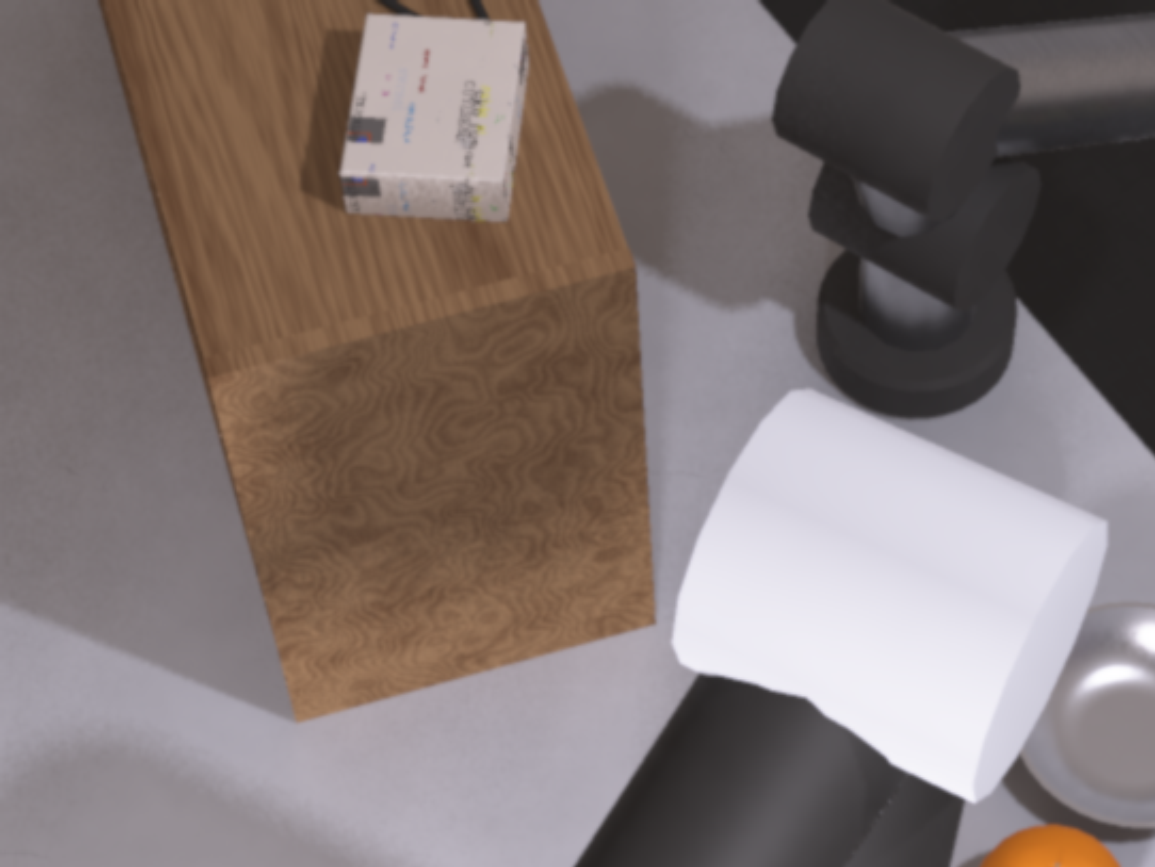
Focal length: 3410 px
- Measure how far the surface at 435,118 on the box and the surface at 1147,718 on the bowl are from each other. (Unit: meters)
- 0.5 m
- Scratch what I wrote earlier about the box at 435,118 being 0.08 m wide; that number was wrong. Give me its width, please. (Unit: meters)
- 0.07 m
